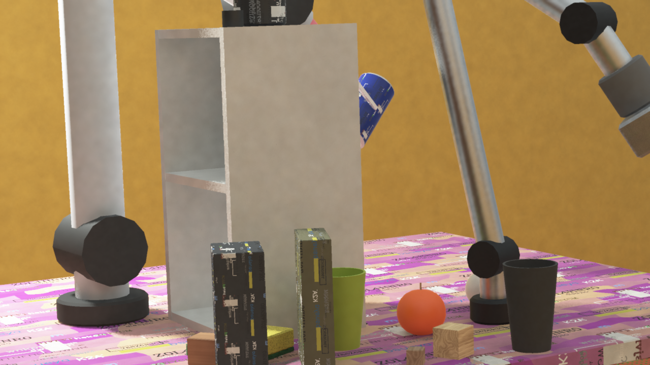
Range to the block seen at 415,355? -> 5.7 feet
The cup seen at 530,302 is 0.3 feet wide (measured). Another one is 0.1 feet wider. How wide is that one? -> 0.4 feet
